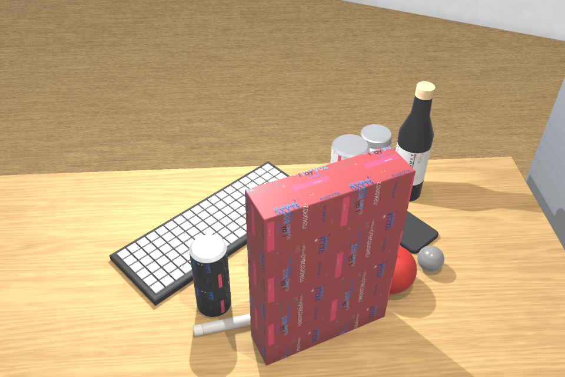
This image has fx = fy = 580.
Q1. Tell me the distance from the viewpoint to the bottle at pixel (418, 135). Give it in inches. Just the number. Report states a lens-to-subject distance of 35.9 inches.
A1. 35.9

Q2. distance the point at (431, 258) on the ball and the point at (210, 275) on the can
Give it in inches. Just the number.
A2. 13

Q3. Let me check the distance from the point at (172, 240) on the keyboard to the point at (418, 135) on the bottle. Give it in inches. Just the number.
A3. 16.4

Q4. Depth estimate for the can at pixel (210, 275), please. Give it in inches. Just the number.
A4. 29.8

